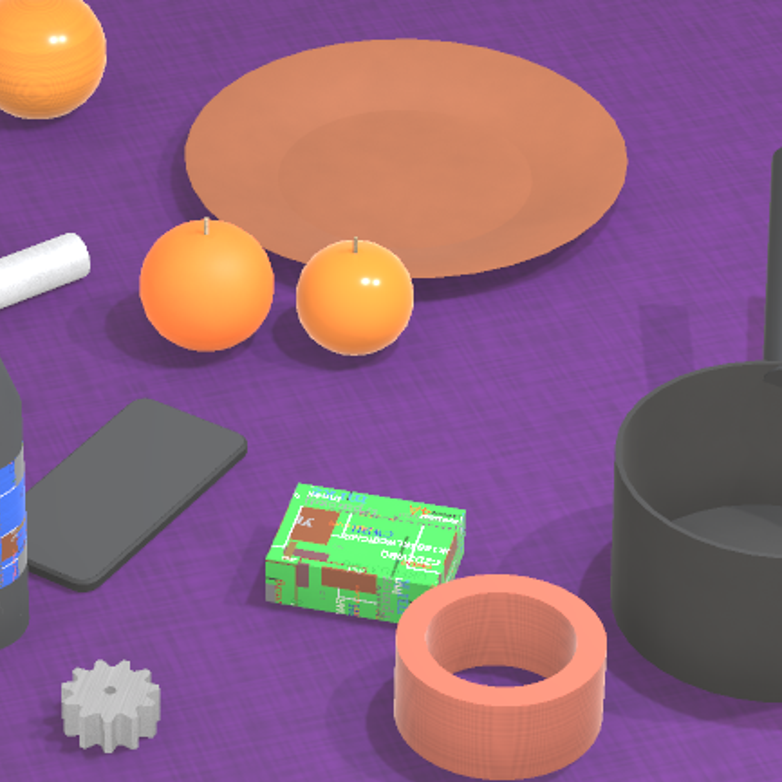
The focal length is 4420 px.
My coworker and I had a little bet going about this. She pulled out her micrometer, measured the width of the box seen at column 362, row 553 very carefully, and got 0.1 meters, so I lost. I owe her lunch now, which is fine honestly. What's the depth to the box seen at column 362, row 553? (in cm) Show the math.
Real size ≈ 10.0 cm (given)
Edges: (272, 540), (456, 570)
Size in pixels = √((456 - 272)² + (570 - 540)²) = 186 px
Distance = focal length × real size / size in pixels = 4420 × 10.0 / 186 = 237.6 cm
